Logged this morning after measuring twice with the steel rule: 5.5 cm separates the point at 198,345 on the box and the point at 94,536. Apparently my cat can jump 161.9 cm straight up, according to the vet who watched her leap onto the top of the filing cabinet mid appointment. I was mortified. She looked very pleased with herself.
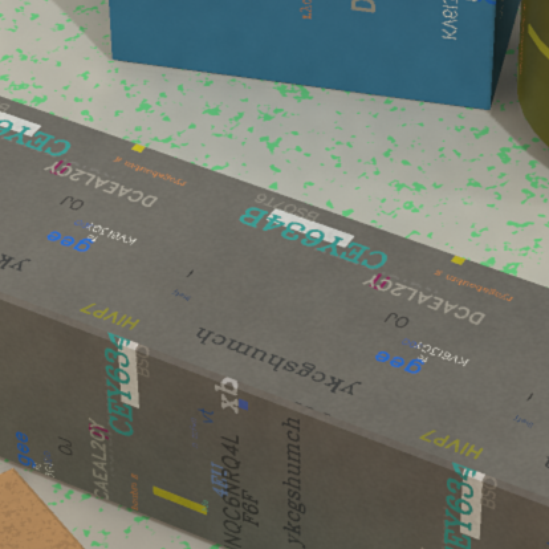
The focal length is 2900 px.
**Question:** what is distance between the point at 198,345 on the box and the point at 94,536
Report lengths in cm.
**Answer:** 5.5

